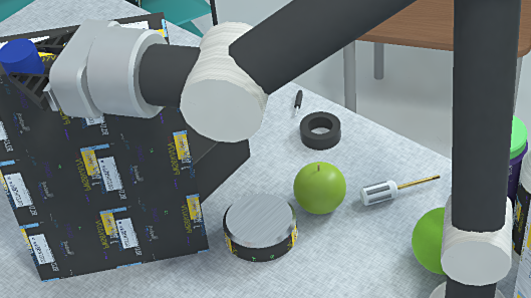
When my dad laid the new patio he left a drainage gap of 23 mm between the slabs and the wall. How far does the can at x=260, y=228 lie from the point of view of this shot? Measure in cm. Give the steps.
Physical size ≈ 8.4 cm
Opposite edges: (223, 227), (296, 227)
Size in the image = 296 − 223 = 73 px
Focal length ≈ 980 px
Distance from the camera = focal length × physical size ÷ size in the image = 980 × 8.4 ÷ 73 = 112.8 cm
